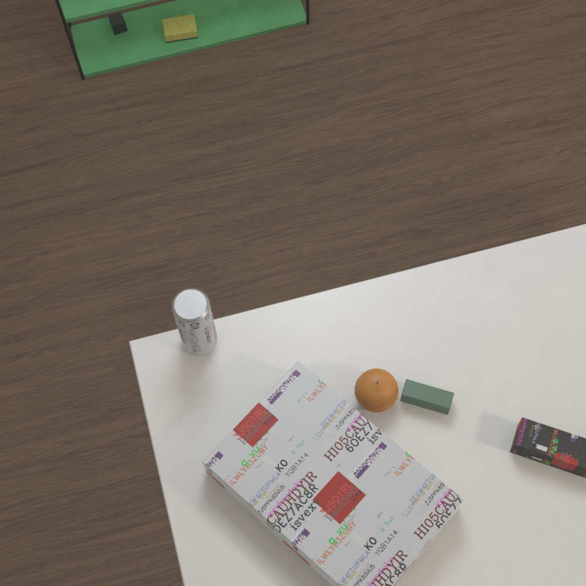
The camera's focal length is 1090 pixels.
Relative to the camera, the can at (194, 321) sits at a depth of 1.51 m.
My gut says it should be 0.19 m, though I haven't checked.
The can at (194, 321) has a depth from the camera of 1.51 m.
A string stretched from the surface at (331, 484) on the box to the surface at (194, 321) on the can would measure 0.29 m.
